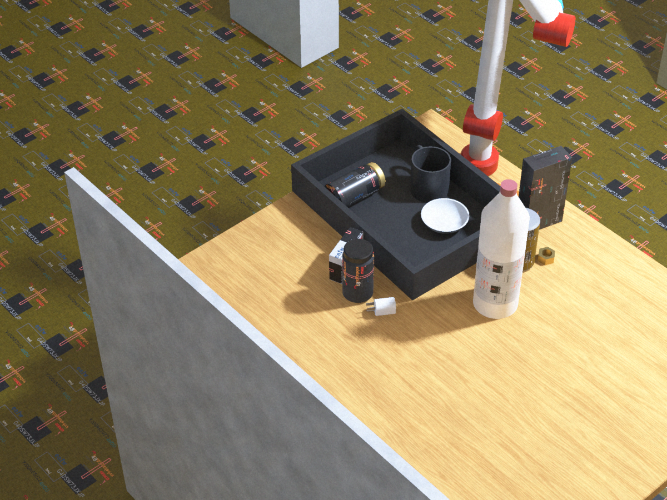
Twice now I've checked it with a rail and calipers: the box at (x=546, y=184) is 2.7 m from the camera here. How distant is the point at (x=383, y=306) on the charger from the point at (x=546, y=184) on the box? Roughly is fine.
0.4 m

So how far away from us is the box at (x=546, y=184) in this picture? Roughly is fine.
The depth is 2.7 m.

